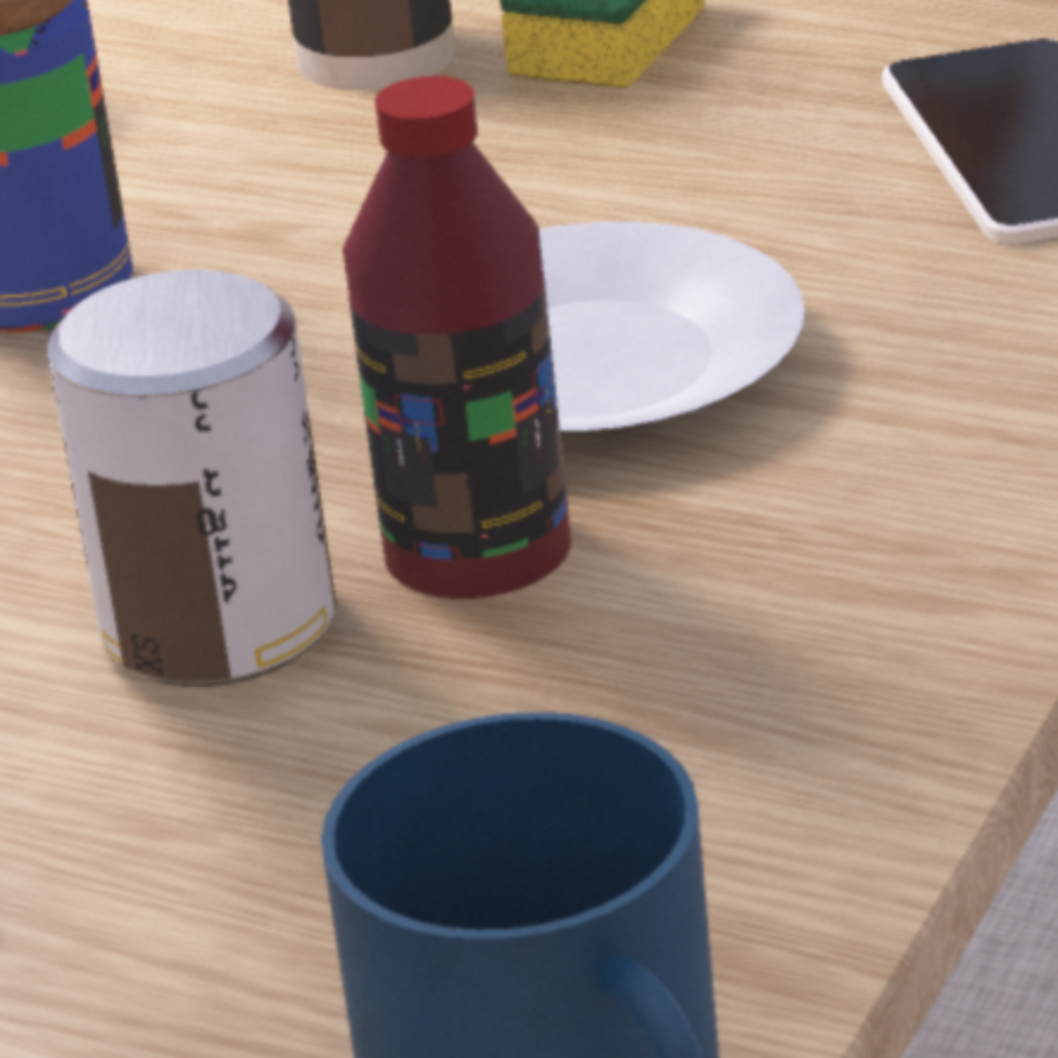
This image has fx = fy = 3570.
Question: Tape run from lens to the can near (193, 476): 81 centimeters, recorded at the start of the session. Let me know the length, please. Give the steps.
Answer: Distance from the camera ≈ 81.0 cm (as stated)
Edges: (161, 275), (229, 683)
Size in the image = √((229 − 161)² + (683 − 275)²) = 414 px
Actual size = distance from the camera × size in the image ÷ focal length = 81.0 × 414 ÷ 3570 = 9.4 cm
